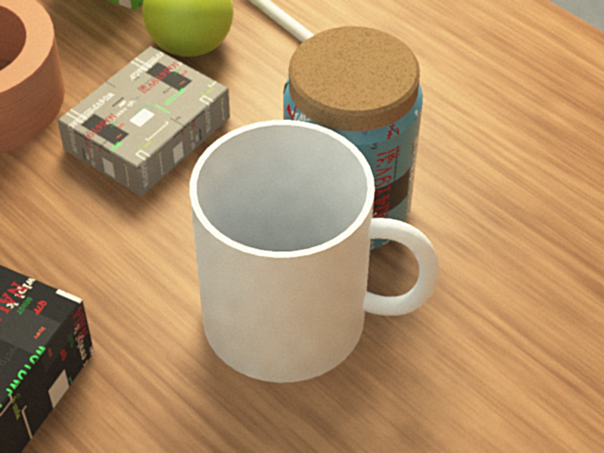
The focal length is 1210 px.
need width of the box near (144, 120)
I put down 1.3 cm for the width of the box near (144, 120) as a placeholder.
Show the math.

Distance from the camera ≈ 74.6 cm
Opposite edges: (91, 165), (196, 72)
Size in pixels = √((196 − 91)² + (165 − 72)²) = 140 px
Physical size = distance from the camera × size in pixels ÷ focal length = 74.6 × 140 ÷ 1210 = 8.6 cm
